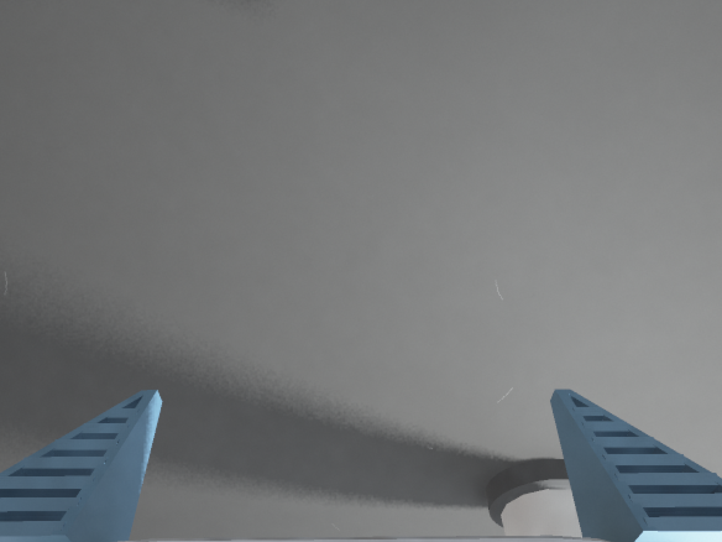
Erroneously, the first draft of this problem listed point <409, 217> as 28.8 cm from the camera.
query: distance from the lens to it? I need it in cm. It's roughly 23.6 centimetres from the lens.
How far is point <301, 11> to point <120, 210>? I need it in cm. Around 12.7 centimetres.
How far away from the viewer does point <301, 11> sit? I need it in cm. I'd say 18 centimetres.
